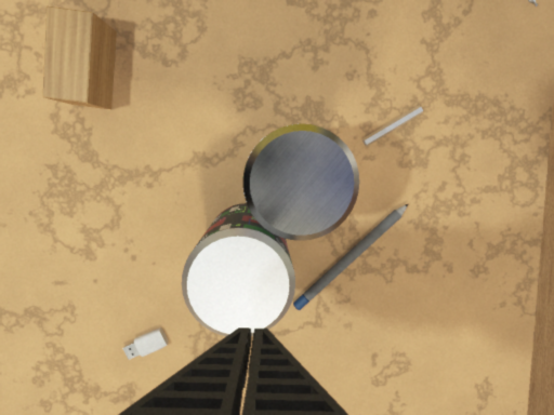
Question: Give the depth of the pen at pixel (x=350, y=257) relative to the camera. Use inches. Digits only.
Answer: 13.7

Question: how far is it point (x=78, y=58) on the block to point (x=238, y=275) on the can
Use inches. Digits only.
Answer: 7.5

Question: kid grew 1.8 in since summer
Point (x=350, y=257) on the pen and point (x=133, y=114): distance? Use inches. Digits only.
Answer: 8.6

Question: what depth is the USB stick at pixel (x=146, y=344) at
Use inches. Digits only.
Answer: 13.9

